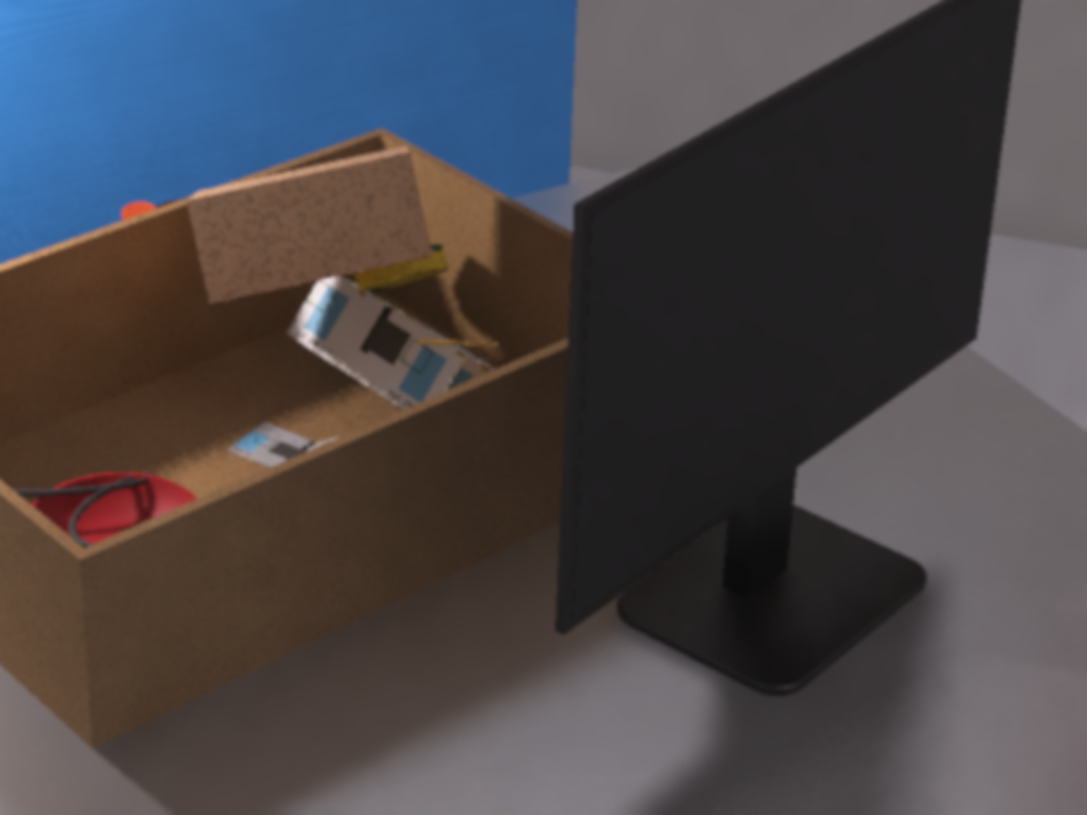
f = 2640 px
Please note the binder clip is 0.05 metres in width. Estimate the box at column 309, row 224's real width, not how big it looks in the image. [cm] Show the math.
Depth ≈ 215.6 cm
Edges: (297, 169), (320, 279)
Apparent size = √((320 - 297)² + (279 - 169)²) = 112 px
Physical size = depth × apparent size / focal length = 215.6 × 112 / 2640 = 9.1 cm
